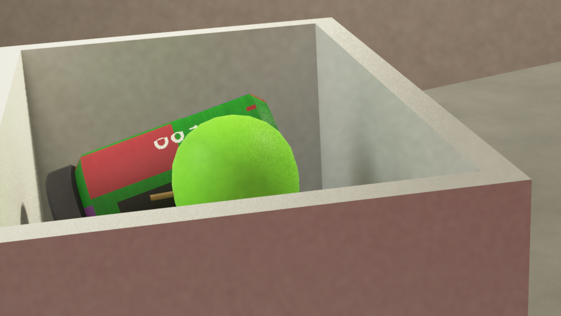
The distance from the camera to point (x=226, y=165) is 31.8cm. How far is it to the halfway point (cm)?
That comes to 15.9cm.
